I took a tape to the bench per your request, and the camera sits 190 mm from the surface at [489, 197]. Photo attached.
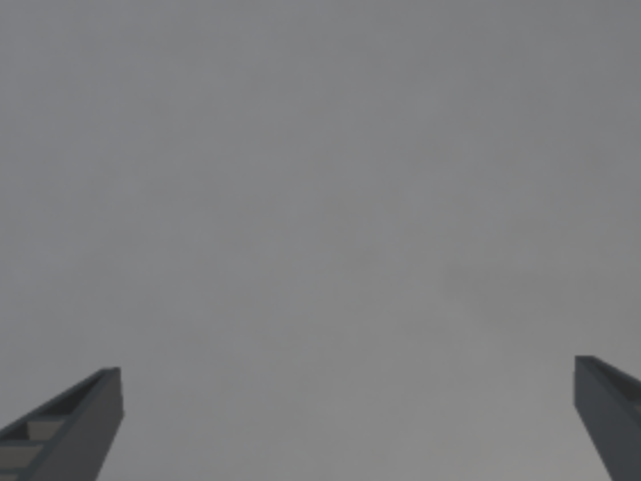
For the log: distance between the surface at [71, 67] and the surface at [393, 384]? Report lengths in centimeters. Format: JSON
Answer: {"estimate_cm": 10.5}
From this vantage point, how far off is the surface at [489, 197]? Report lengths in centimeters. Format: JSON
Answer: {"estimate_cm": 19}
